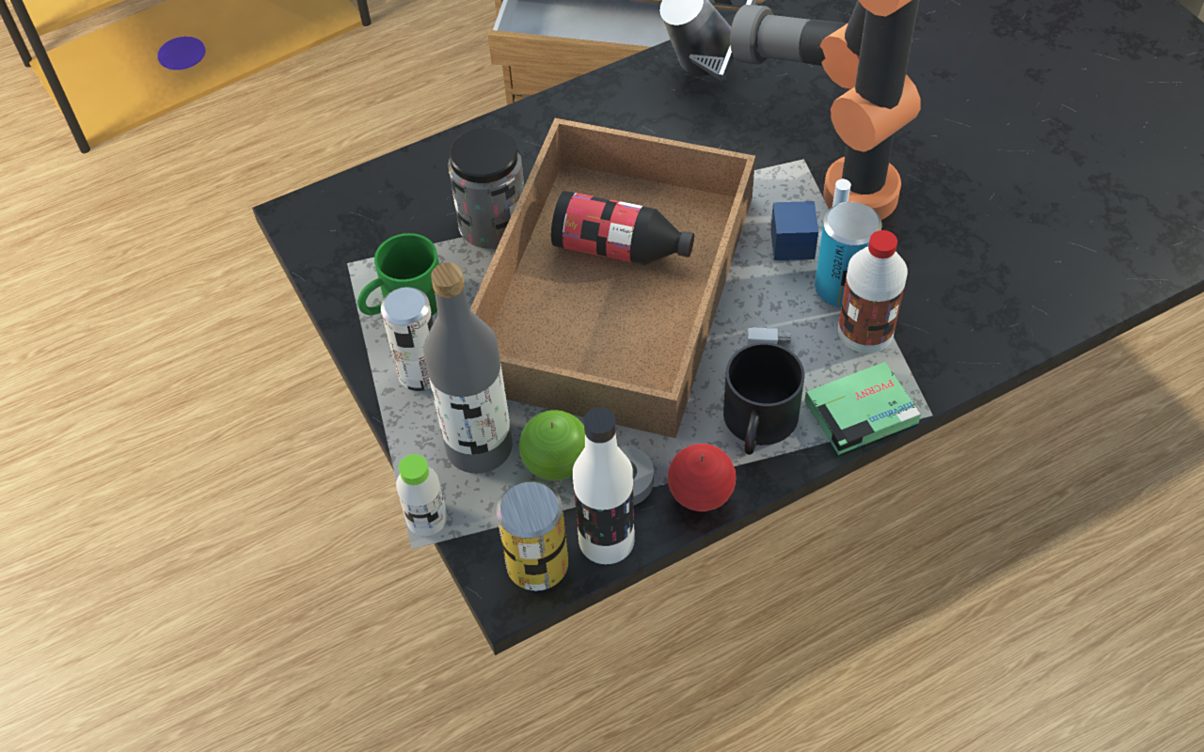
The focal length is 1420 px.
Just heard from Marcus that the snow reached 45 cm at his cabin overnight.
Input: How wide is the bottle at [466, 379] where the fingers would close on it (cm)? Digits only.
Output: 7
